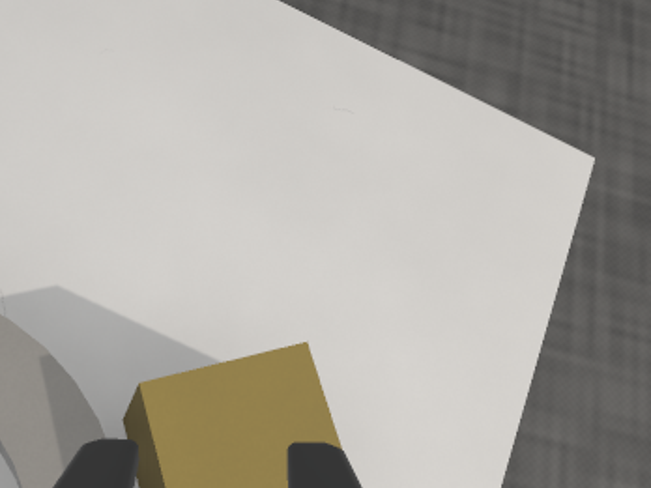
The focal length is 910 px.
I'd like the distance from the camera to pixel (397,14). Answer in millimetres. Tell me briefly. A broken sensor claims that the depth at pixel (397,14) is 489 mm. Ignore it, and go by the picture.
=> The depth is 289 mm.
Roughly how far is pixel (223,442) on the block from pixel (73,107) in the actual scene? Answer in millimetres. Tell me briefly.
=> approx 109 mm
